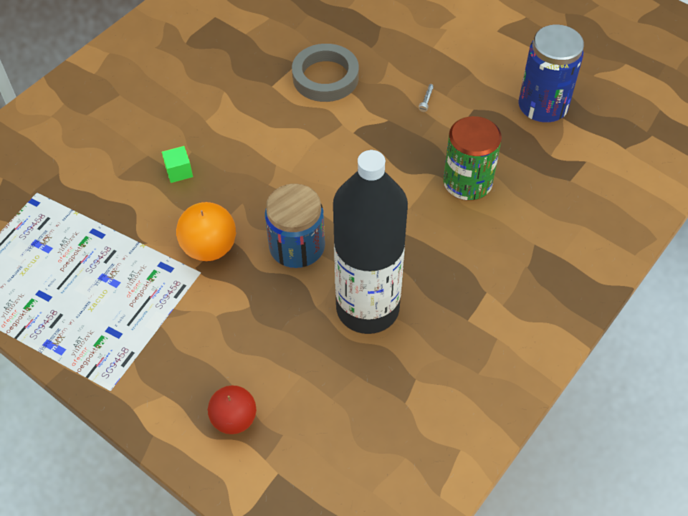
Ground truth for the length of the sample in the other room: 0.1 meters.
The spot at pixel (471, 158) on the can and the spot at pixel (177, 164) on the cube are 0.43 meters apart.
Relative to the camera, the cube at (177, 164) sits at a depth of 1.38 meters.
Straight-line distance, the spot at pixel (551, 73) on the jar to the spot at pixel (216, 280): 0.58 meters.
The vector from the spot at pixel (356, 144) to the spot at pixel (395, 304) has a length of 0.33 meters.
